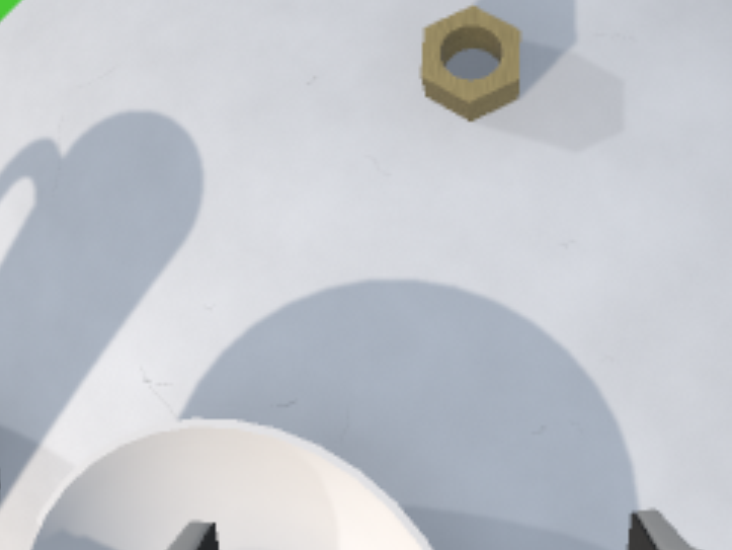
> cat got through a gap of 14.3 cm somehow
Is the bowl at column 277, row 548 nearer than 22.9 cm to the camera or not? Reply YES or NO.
NO.
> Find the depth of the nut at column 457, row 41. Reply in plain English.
The nut at column 457, row 41 sits about 29 cm away.
